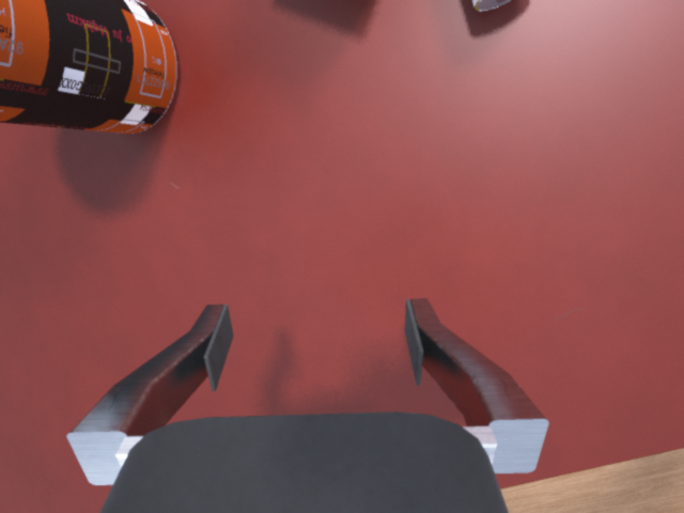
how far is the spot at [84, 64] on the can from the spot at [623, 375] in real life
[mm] Roughly 285 millimeters
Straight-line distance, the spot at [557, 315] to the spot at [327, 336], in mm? Roughly 122 millimeters
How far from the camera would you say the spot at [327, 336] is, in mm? Roughly 249 millimeters
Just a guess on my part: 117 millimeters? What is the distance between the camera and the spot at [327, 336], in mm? Roughly 249 millimeters
